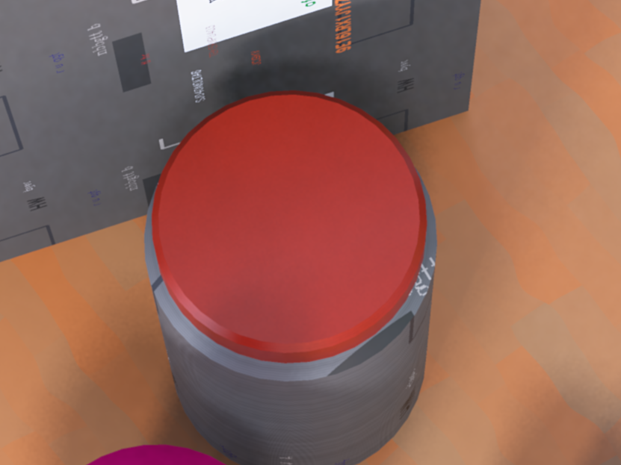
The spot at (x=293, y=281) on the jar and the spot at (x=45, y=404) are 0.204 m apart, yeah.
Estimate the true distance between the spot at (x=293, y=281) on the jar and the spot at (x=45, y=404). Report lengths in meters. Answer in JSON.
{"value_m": 0.204}
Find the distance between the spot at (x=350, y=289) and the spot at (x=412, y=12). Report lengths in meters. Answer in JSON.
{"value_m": 0.129}
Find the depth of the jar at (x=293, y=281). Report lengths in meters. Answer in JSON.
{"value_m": 0.93}
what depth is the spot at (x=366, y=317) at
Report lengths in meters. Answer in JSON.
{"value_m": 0.926}
